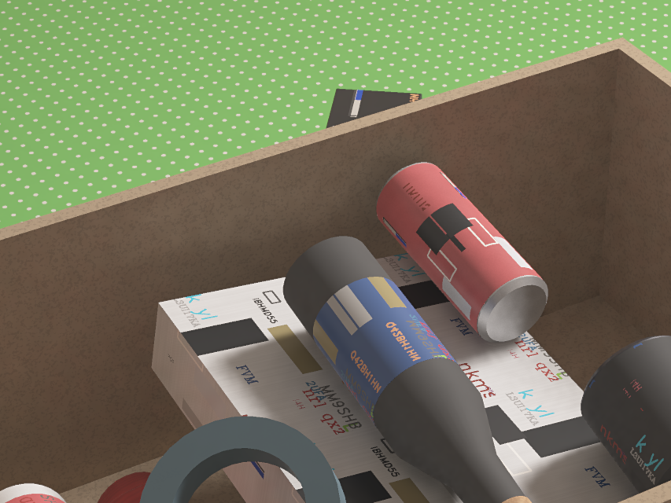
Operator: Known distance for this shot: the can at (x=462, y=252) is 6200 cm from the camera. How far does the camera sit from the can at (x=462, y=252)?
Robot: About 125.9 cm, going by the photo. Is 6200 cm a typo?
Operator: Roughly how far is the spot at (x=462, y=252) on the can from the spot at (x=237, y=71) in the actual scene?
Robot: 241.6 cm
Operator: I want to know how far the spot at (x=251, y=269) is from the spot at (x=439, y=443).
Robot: 26.2 cm
